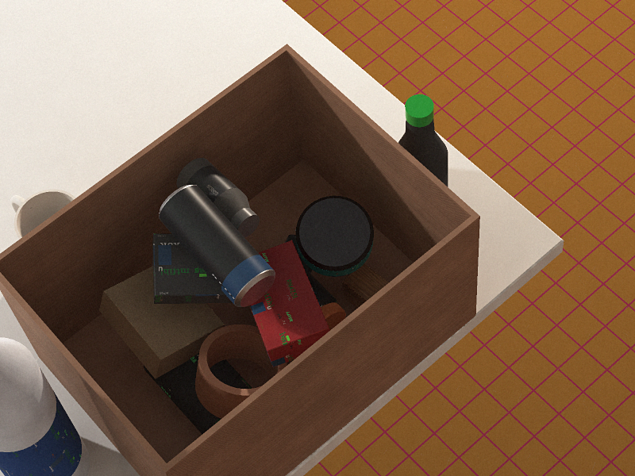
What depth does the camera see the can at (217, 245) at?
5 feet

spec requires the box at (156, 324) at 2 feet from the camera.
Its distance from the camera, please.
5 feet

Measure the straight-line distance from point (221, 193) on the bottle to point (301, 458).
1 foot

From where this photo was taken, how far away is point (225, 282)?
5 feet

